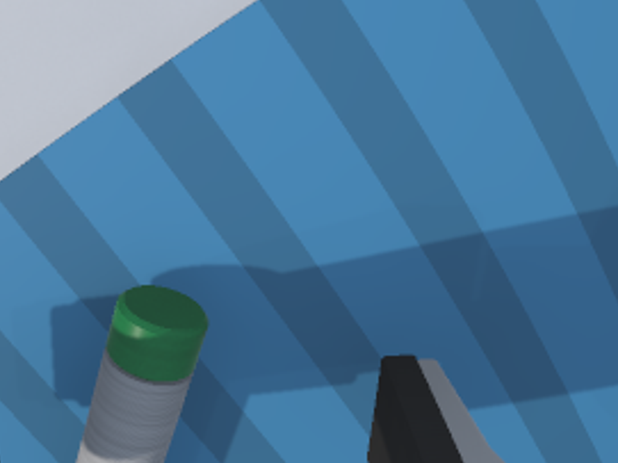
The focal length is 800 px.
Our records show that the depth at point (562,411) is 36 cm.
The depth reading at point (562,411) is 36 cm.
